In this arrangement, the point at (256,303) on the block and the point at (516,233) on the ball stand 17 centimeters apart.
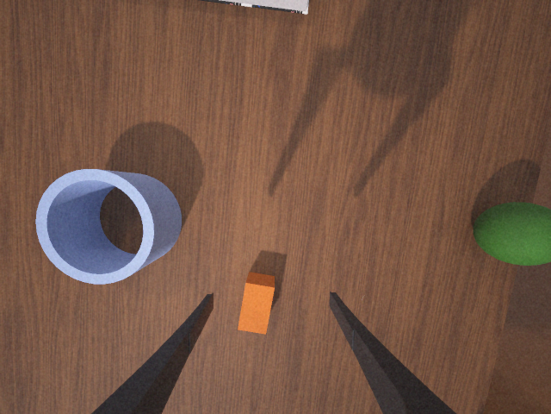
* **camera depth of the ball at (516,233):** 12 centimeters
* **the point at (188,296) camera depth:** 16 centimeters
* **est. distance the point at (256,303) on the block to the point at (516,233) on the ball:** 17 centimeters
